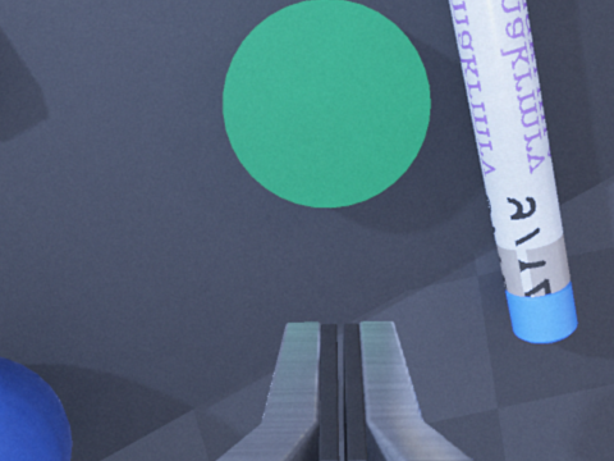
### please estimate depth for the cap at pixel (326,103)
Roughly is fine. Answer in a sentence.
I'd estimate 13 cm.

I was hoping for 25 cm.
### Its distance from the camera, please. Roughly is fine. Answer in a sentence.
I'd say 13 cm.

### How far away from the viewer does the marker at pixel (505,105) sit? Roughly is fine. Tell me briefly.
13 cm or so.

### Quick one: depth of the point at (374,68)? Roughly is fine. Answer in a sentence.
The point at (374,68) sits about 13 cm away.

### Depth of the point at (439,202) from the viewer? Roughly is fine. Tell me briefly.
15 cm from the camera.

